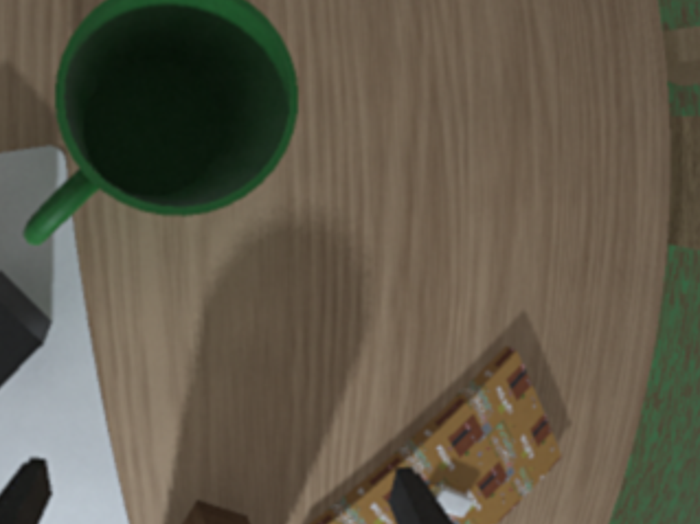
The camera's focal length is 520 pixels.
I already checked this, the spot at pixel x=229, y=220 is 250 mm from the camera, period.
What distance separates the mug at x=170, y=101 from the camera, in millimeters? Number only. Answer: 224
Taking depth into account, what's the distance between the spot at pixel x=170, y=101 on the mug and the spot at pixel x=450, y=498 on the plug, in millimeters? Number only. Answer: 292
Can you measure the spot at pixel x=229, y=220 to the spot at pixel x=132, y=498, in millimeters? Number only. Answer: 162
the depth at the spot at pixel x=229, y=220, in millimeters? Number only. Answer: 250
